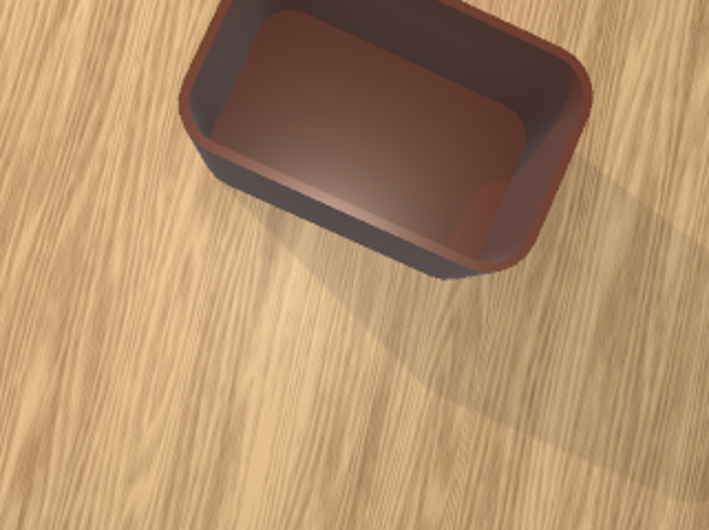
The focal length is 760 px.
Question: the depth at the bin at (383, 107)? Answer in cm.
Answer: 32.9 centimeters

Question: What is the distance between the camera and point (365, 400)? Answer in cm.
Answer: 32.4 centimeters

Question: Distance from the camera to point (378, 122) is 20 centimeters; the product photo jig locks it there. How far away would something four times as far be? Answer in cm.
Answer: 80 centimeters

